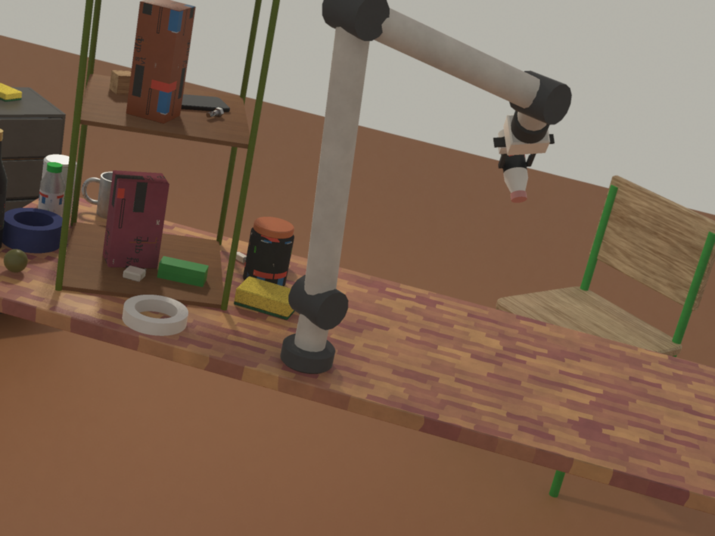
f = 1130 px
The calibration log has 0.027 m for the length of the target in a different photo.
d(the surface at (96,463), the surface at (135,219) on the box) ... 1.14 m
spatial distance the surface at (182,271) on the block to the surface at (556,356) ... 0.74 m
